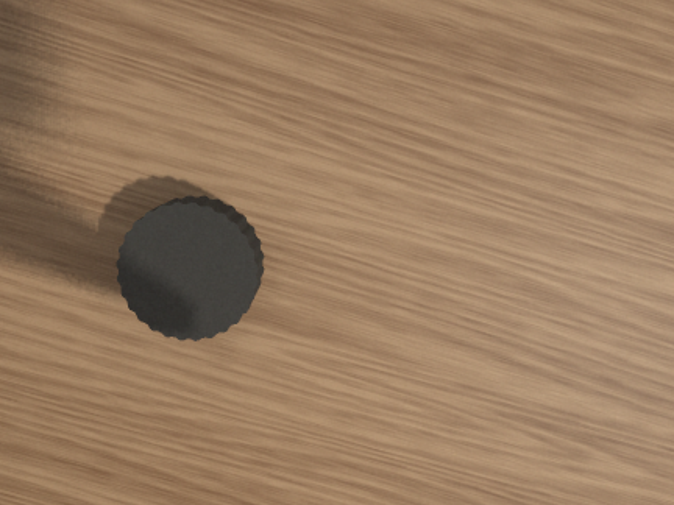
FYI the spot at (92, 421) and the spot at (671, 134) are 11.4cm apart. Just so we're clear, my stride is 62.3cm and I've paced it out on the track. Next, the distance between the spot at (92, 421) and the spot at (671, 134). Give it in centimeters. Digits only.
11.4
